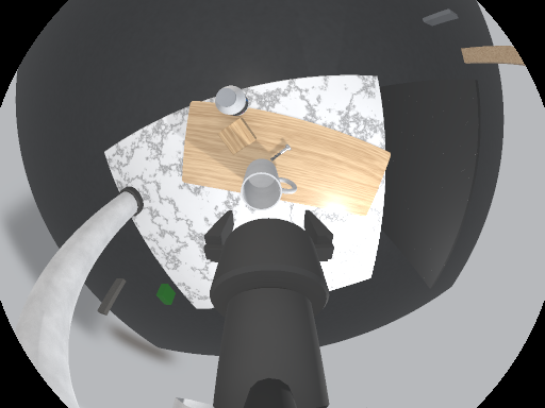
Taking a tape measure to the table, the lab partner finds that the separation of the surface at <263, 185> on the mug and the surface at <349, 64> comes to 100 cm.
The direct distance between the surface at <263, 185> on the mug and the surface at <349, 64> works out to 100 cm.
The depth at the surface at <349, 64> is 75.2 cm.
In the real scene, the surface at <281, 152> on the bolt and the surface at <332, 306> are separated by 203.5 cm, point to point.
